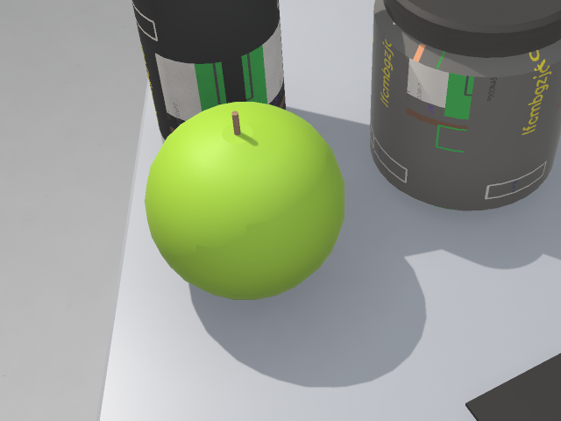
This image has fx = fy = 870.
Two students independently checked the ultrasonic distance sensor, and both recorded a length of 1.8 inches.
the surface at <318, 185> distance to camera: 13 inches
